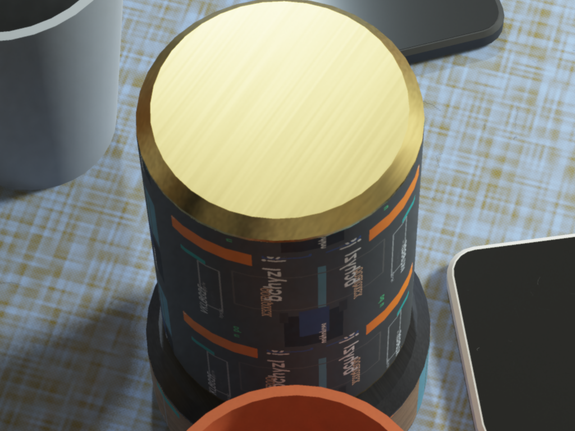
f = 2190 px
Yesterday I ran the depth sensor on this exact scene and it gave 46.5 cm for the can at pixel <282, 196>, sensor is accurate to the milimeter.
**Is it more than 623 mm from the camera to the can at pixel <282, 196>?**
No

